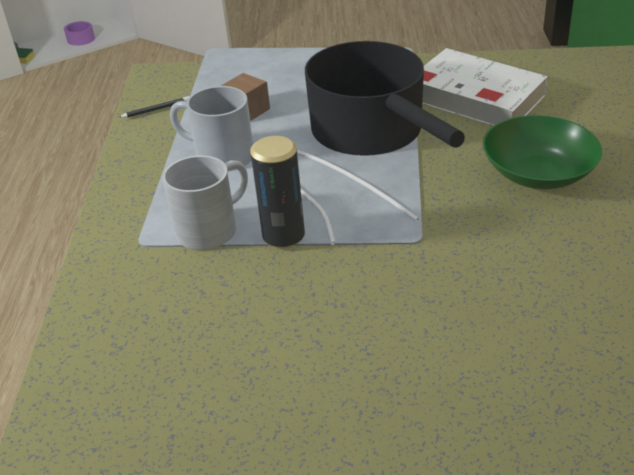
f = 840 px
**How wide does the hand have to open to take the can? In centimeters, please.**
~5.1 cm

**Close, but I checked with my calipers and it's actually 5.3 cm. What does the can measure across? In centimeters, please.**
5.3 cm

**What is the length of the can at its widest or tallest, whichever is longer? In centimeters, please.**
~14.4 cm

